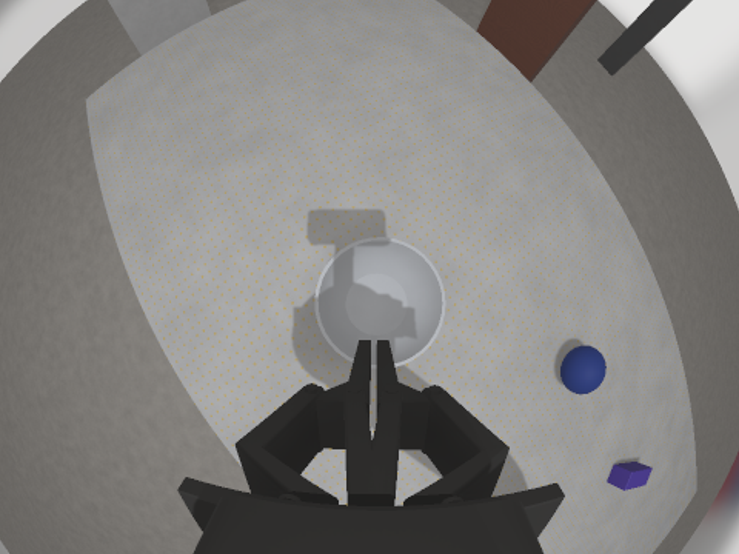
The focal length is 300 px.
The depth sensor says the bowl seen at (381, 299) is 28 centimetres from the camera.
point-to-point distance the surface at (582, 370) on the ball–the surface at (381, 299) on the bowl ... 22.3 centimetres
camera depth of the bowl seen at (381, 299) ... 28 centimetres
